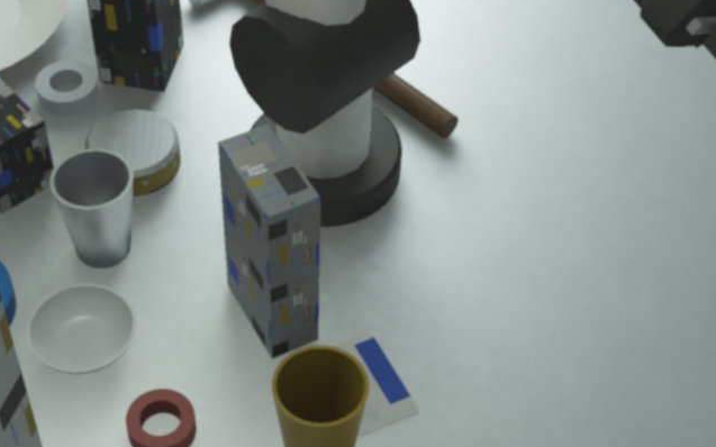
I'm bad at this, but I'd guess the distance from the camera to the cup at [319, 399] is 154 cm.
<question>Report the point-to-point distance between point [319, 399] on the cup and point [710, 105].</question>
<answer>52.9 cm.</answer>
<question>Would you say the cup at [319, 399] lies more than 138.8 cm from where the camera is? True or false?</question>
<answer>False.</answer>
